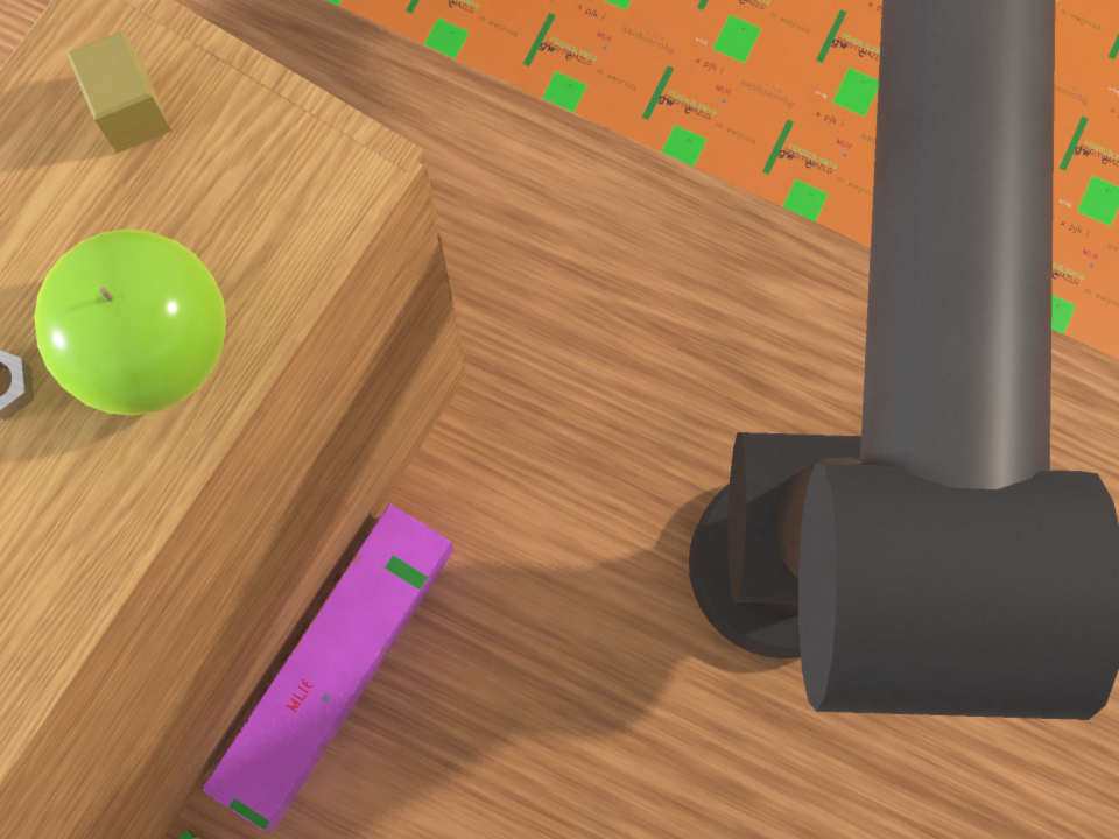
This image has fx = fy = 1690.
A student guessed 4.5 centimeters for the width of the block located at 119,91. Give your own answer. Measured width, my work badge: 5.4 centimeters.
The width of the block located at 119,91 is 2.6 centimeters.
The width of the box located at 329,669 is 4.9 centimeters.
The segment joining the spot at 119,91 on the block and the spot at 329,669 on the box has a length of 44.2 centimeters.
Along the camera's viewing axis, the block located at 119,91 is 69.5 centimeters out.
